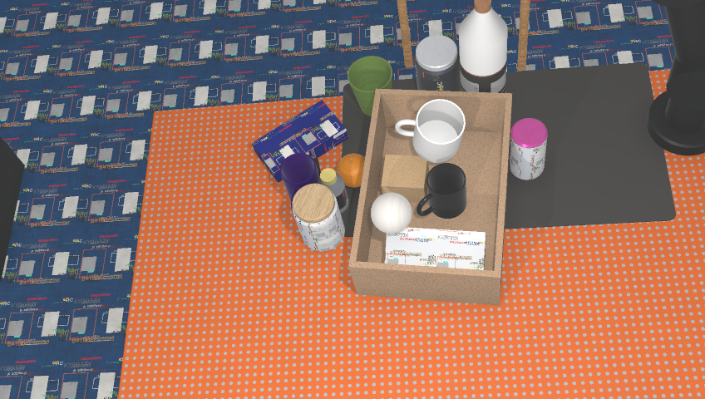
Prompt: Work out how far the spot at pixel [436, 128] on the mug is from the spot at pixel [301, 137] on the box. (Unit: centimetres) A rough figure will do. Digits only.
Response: 27

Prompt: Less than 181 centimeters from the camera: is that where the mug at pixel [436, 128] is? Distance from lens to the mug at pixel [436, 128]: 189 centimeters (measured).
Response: No

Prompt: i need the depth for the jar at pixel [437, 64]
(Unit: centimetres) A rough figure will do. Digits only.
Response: 187

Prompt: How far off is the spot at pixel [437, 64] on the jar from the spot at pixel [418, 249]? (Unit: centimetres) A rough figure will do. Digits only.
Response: 40

